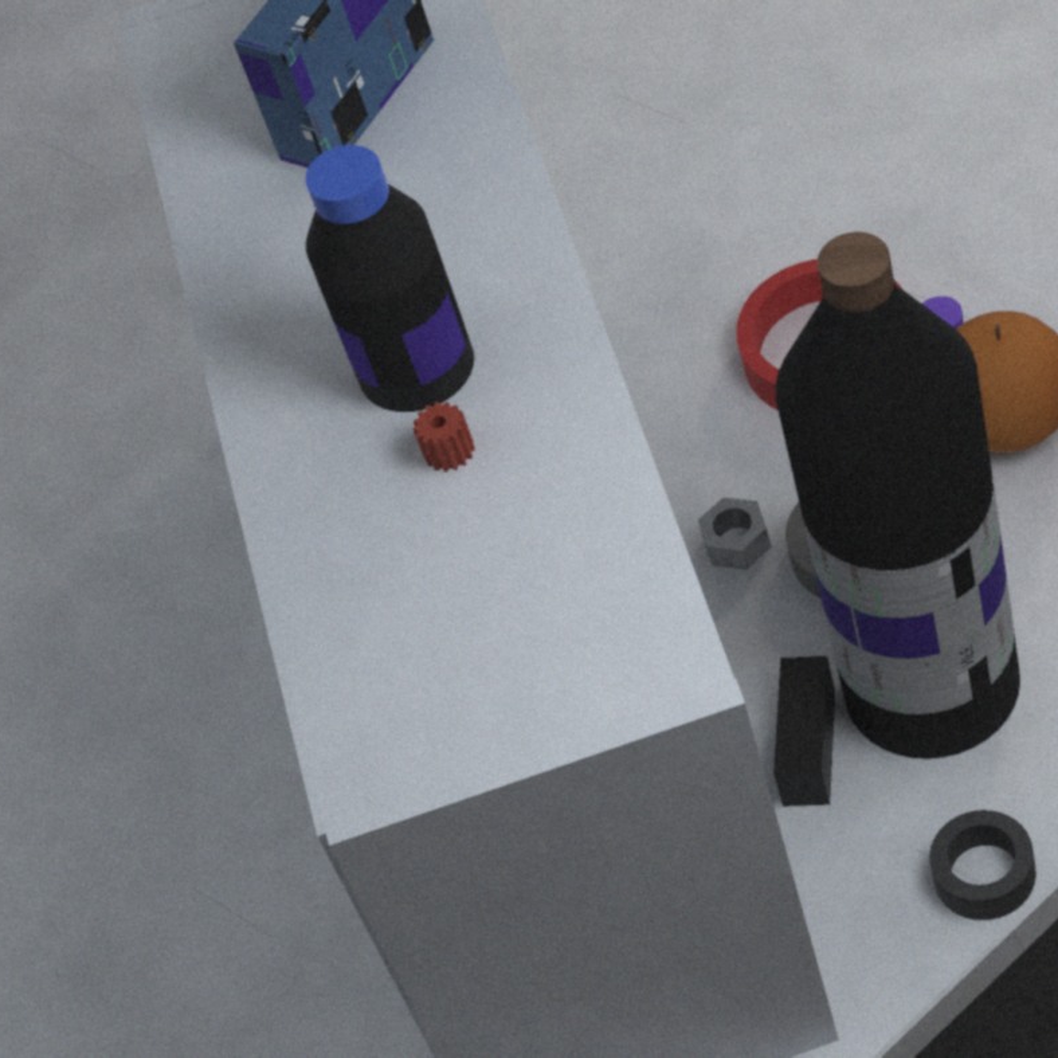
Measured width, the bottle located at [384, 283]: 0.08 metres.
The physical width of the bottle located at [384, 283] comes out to 0.08 metres.
